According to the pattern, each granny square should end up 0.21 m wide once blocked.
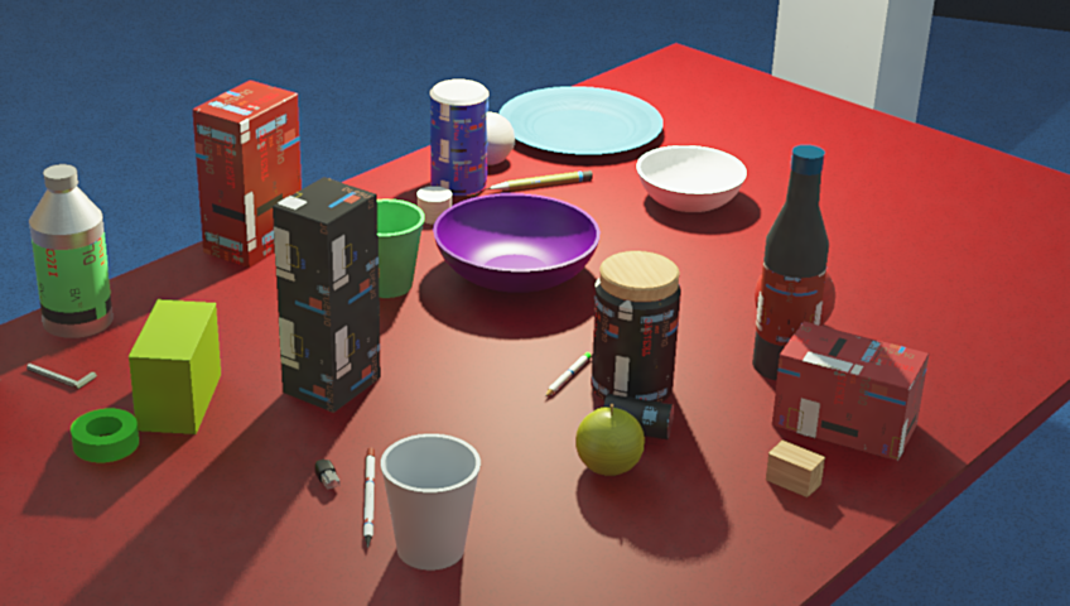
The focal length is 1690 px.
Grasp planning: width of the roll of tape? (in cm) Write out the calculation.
Distance from the camera: about 149.1 cm
Opposite edges: (72, 435), (138, 435)
Apparent size = 138 - 72 = 66 px
True size = distance from the camera * apparent size / focal length = 149.1 * 66 / 1690 = 5.8 cm
